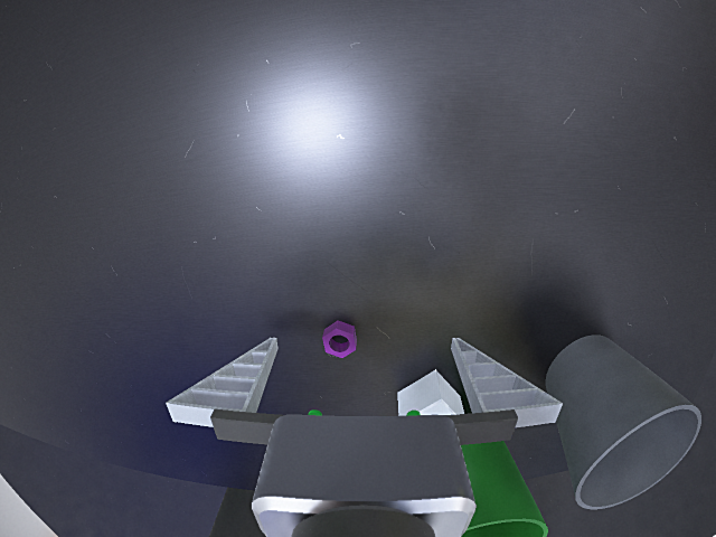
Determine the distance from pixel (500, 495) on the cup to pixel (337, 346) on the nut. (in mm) approx. 139 millimeters
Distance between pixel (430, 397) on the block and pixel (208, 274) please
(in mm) approx. 160 millimeters
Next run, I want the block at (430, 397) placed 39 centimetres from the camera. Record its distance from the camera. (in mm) approx. 214 millimeters
